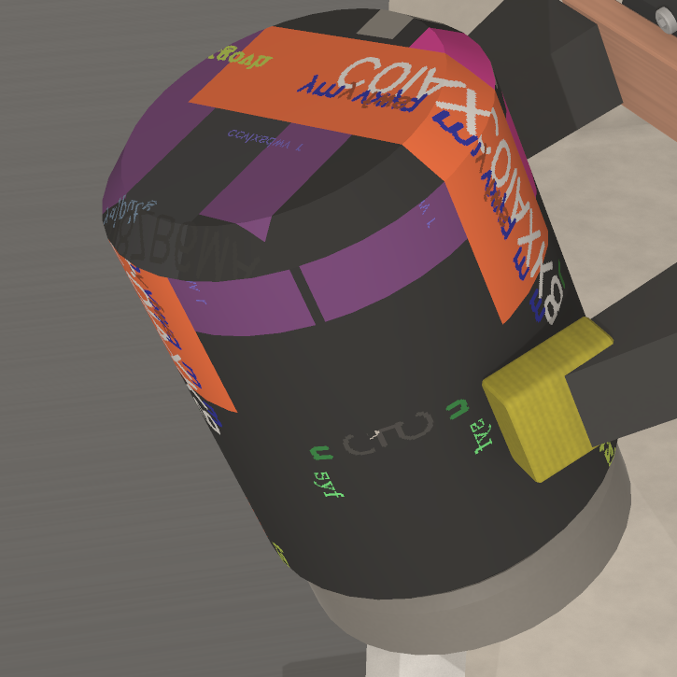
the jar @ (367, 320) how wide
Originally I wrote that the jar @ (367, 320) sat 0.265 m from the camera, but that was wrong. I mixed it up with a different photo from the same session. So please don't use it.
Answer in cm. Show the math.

Depth ≈ 35.6 cm
Opposite edges: (197, 404), (566, 266)
Size in pixels = sqrt((566 - 197)^2 + (404 - 266)^2) = 394 px
Focal length ≈ 2150 px
True size = depth * size in pixels / focal length = 35.6 * 394 / 2150 = 6.5 cm
